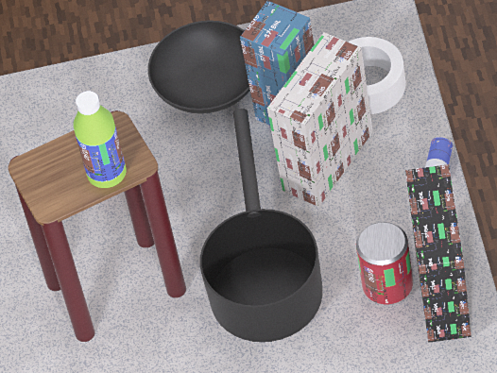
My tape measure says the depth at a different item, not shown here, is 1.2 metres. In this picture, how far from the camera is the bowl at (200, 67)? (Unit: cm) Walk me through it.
Physical size ≈ 15.1 cm
Edges: (147, 72), (244, 63)
Size in pixels = √((244 - 147)² + (72 - 63)²) = 97 px
Focal length ≈ 2770 px
Depth = focal length × physical size / size in pixels = 2770 × 15.1 / 97 = 431.2 cm
